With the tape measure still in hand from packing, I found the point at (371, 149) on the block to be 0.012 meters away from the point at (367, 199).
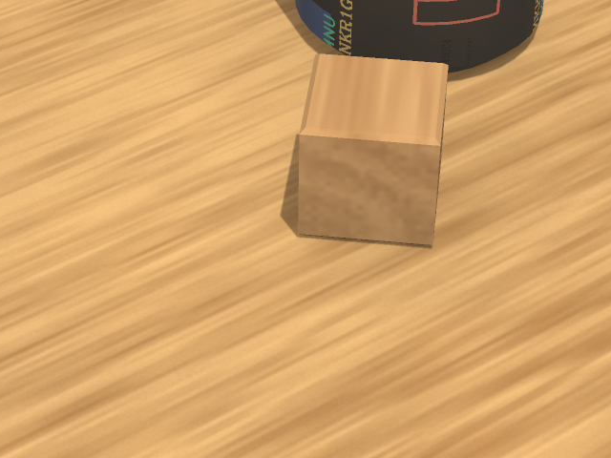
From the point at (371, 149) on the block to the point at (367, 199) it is 0.012 meters.
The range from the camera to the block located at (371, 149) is 0.335 meters.
